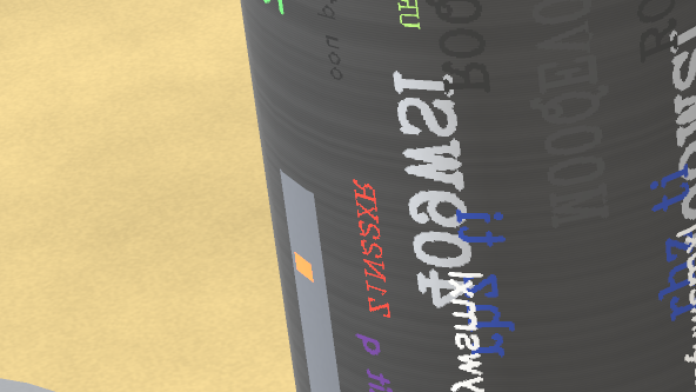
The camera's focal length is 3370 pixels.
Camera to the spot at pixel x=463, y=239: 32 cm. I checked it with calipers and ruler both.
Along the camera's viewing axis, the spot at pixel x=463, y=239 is 32 cm out.
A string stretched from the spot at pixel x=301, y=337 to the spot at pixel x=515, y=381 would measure 3 cm.
